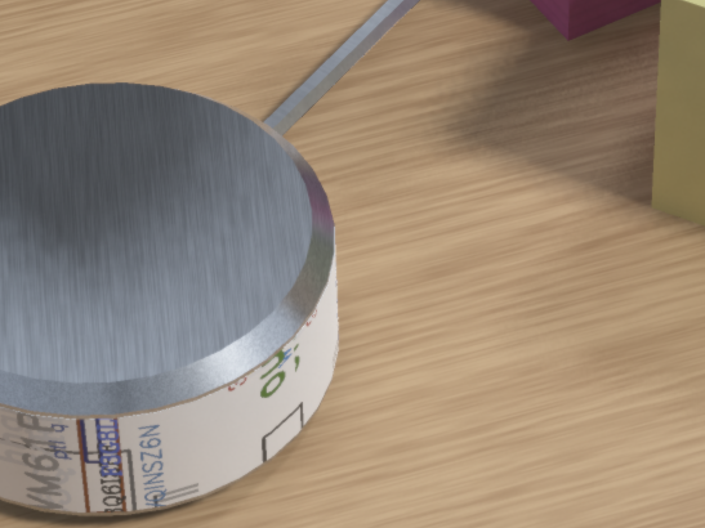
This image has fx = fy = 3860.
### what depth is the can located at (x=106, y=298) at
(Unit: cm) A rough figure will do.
69 cm

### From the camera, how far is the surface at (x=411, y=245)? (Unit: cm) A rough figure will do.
74 cm

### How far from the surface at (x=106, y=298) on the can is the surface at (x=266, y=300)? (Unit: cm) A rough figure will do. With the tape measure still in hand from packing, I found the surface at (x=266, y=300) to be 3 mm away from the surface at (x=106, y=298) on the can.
I think there's been a mix-up: it looks like 3 cm, not 3 mm.

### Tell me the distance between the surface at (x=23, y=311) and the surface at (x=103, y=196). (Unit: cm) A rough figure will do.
3 cm

